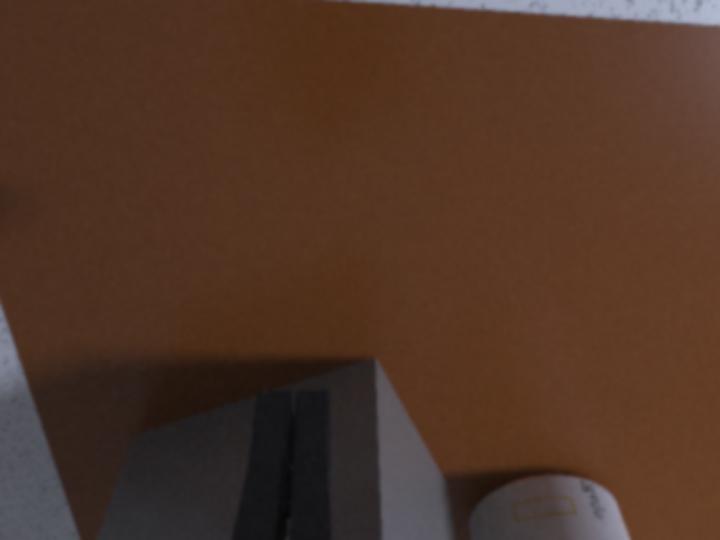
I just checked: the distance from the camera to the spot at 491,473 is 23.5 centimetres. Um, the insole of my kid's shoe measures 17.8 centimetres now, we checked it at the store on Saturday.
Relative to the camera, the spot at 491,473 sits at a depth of 23.5 centimetres.
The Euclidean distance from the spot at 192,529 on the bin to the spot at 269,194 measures 9.7 centimetres.
